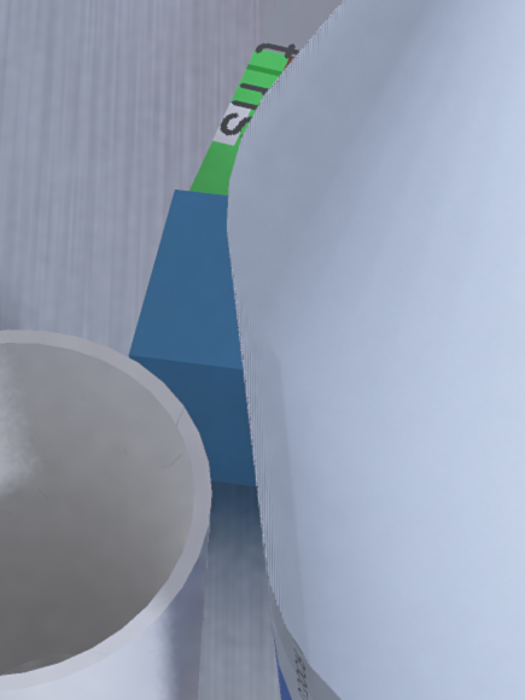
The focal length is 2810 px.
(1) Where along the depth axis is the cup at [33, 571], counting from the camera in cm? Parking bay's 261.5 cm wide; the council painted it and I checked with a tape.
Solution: roughly 57.2 cm
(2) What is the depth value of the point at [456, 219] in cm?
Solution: roughly 32.8 cm
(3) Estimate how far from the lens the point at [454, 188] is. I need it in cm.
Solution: roughly 32.7 cm
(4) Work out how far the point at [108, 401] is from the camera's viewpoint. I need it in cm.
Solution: roughly 52.6 cm
